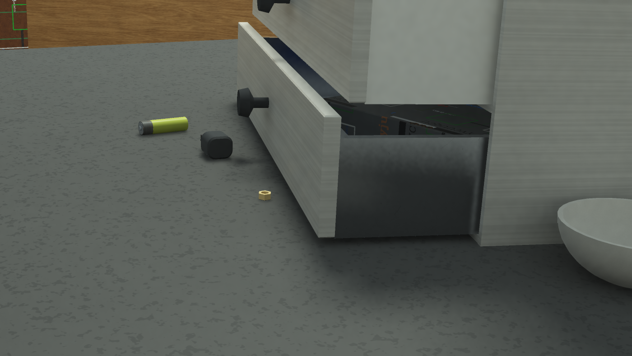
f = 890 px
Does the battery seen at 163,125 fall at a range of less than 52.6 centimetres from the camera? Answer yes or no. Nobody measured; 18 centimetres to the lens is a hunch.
No
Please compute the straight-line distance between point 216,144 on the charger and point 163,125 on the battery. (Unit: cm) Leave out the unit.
10.5
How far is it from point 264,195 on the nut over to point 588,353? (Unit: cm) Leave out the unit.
30.9
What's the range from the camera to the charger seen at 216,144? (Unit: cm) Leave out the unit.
82.5
